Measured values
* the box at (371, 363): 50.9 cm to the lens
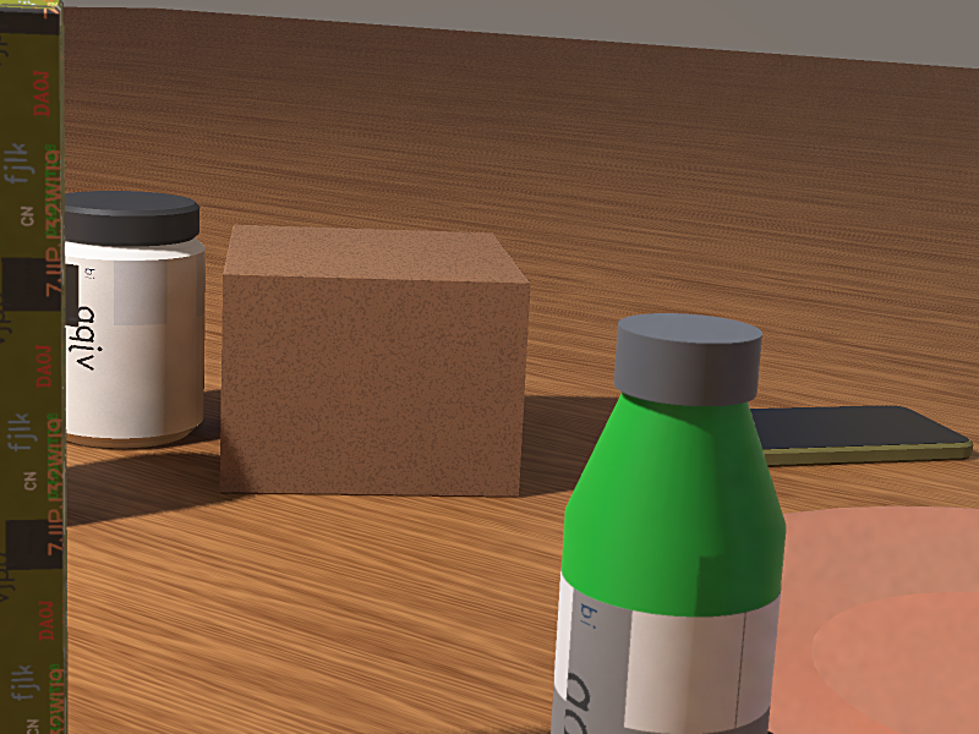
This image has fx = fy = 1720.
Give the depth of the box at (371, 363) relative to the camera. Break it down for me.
Distance = 50.9 cm (as stated)
No estimate is needed, so the answer is 50.9 cm.
